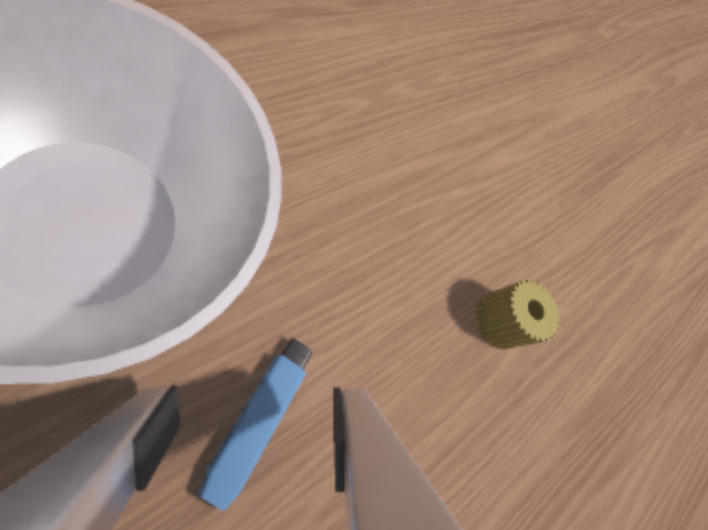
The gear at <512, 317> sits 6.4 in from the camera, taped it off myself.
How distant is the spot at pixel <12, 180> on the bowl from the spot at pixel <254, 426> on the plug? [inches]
3.7 in.

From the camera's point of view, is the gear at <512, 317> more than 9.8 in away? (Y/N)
N.

